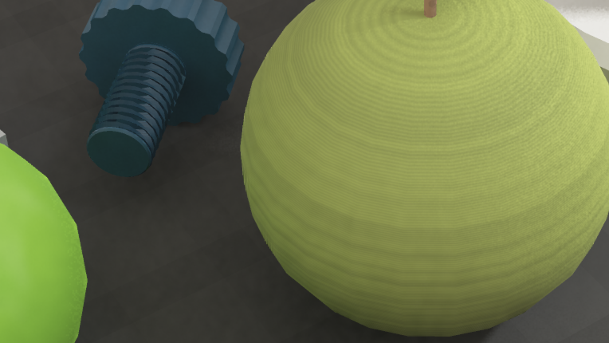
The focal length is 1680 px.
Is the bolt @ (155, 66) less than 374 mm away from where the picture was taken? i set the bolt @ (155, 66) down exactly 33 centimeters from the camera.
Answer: yes
